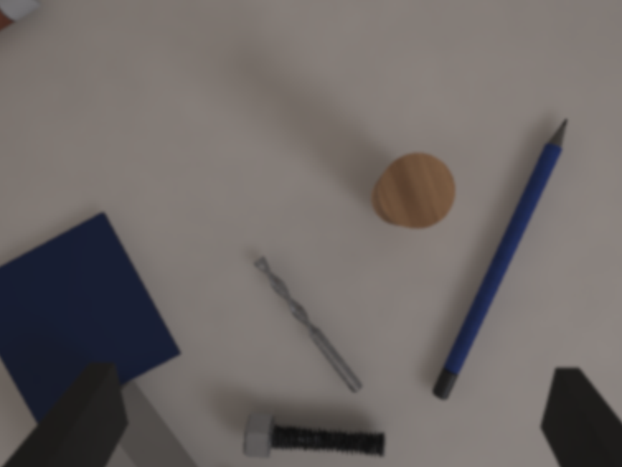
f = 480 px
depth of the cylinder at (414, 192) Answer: Roughly 164 mm.
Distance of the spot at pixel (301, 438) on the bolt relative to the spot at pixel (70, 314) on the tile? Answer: Roughly 128 mm.
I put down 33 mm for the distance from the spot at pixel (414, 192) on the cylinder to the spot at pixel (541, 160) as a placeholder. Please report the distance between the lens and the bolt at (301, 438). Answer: Roughly 226 mm.
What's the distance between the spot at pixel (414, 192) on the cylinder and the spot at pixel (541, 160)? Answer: Roughly 92 mm.
